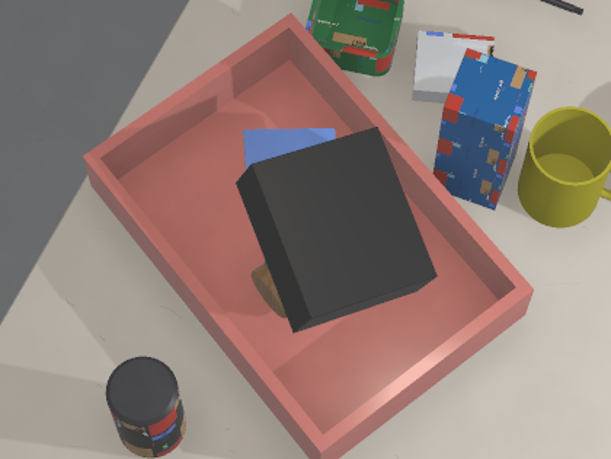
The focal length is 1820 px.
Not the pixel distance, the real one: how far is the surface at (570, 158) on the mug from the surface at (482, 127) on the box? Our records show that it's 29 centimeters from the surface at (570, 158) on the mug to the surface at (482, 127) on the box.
According to the information above, 29 centimeters.
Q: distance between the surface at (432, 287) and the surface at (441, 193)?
It comes to 14 centimeters.
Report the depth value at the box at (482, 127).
234 centimeters from the camera.
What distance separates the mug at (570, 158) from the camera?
That's 258 centimeters.
